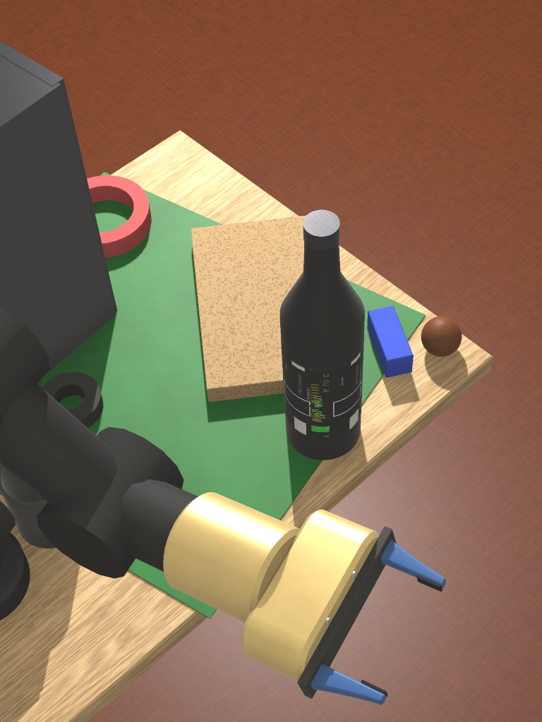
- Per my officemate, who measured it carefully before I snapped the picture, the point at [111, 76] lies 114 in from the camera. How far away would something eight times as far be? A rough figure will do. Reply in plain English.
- That comes to 912 in.
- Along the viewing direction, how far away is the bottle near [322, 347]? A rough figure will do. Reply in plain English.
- Depth: 40 in.
